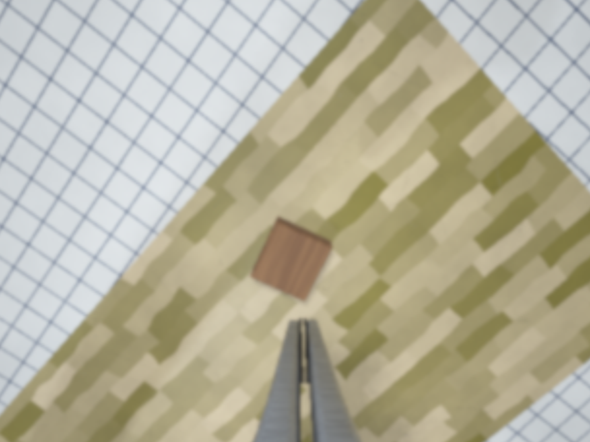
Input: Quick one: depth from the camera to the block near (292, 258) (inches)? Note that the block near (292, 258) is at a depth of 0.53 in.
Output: About 10.1 in, going by the photo. Is 0.53 in a typo?
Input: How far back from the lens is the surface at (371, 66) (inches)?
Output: Around 10 in
